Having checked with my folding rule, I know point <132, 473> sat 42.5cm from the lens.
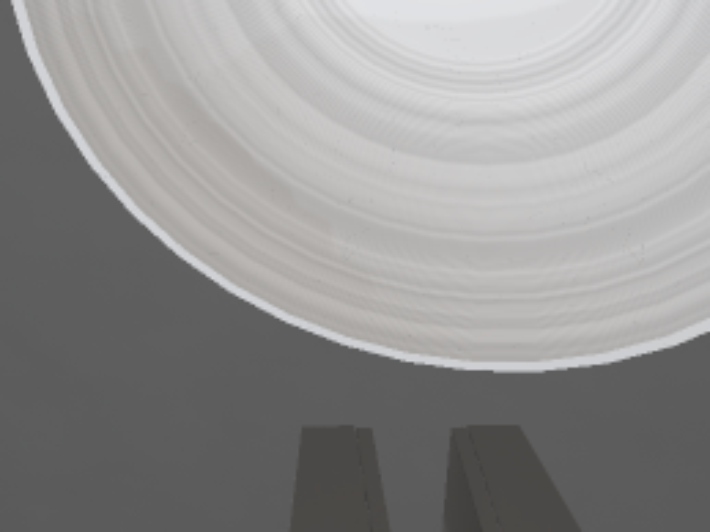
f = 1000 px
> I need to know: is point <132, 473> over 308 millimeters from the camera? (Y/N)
Y
